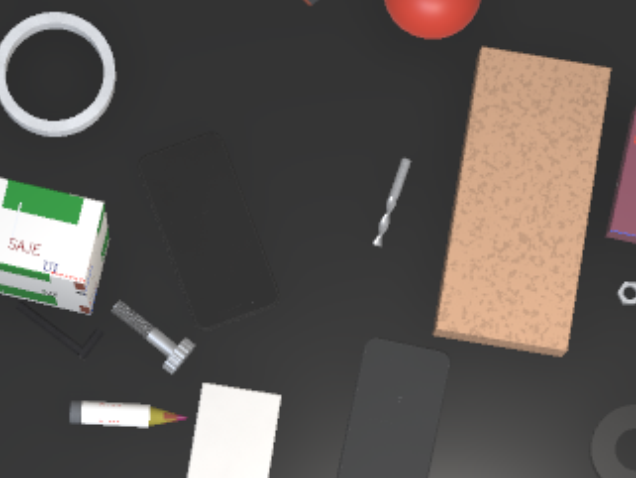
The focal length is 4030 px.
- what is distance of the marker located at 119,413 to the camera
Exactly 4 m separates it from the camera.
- 4 m.
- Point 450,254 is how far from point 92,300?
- About 0.36 m.
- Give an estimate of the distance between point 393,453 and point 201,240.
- About 0.29 m.
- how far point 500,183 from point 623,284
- About 0.17 m.
